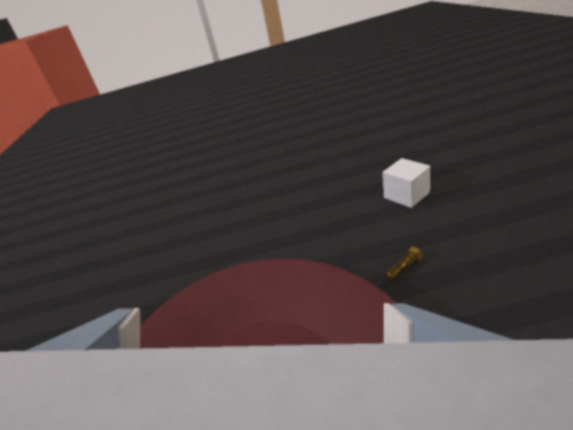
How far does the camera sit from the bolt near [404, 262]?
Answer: 10.1 inches
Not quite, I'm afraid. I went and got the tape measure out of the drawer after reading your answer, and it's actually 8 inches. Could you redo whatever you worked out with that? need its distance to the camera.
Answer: 8 inches
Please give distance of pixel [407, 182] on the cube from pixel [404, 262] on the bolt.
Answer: 2.3 inches
